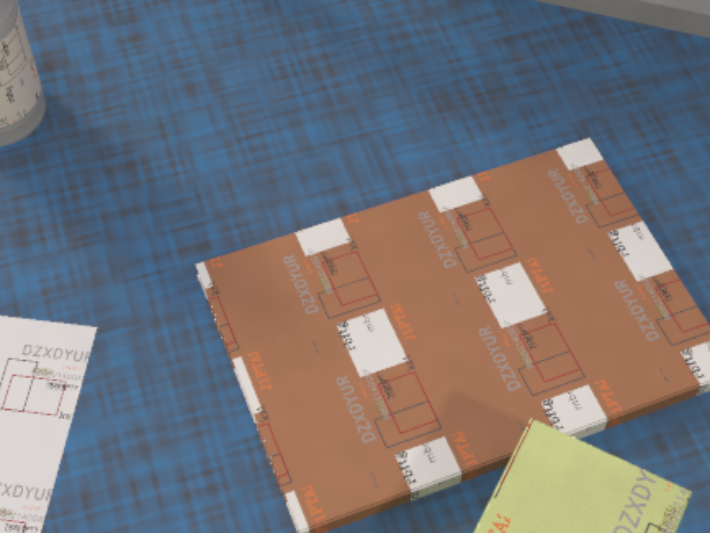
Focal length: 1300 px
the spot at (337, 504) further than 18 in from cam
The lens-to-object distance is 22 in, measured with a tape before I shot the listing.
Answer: Yep.
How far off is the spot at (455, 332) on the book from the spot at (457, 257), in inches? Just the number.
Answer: 1.6
